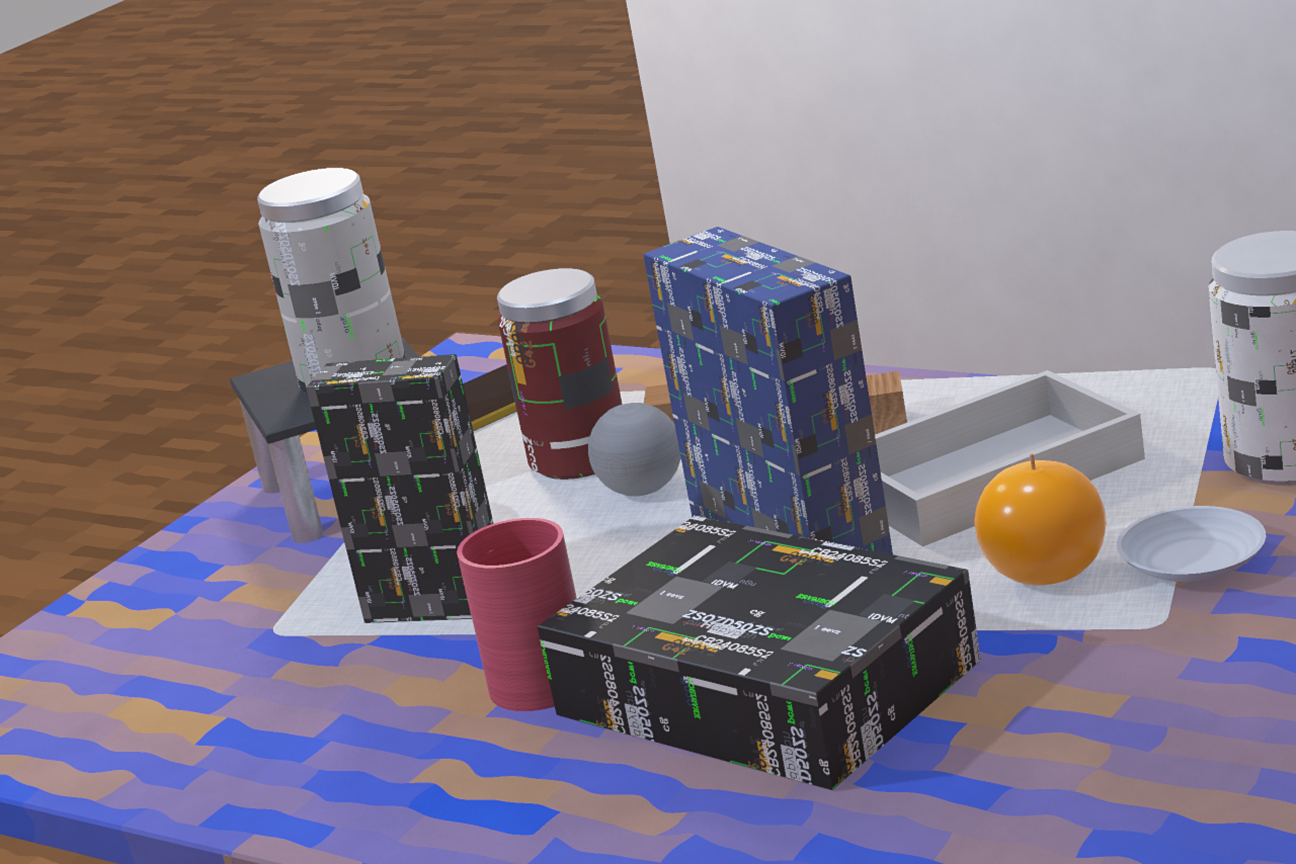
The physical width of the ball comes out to 0.06 meters.
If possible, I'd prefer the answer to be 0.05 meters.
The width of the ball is 0.06 meters.
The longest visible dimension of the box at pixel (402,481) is 0.18 meters.
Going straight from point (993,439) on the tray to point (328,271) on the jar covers 0.48 meters.
